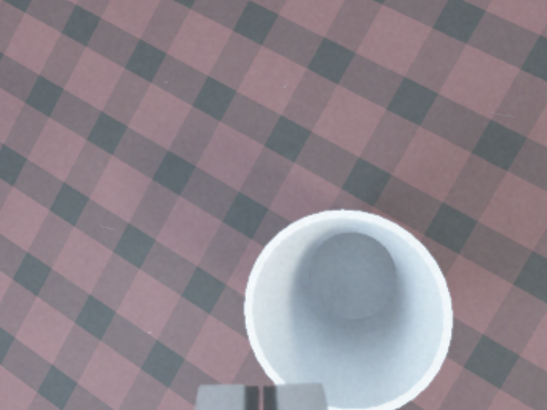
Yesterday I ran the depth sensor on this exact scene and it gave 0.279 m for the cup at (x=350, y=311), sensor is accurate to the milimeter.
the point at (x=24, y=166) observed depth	0.316 m
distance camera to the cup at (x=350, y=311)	0.279 m
